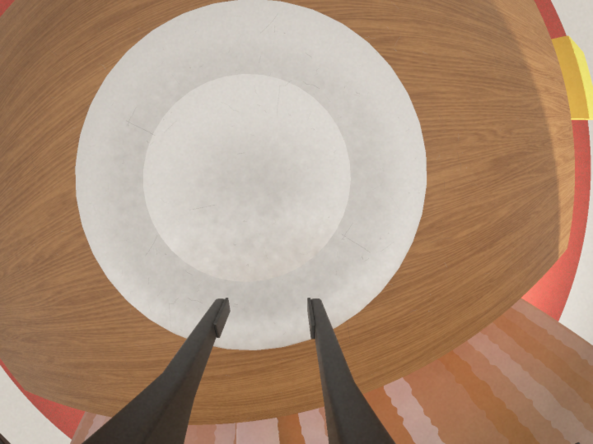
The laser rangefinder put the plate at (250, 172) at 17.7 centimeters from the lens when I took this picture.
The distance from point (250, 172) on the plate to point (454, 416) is 65.7 centimeters.
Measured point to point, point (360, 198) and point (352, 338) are 16.1 centimeters apart.
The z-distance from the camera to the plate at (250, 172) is 17.7 centimeters.
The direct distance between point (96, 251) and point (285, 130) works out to 19.5 centimeters.
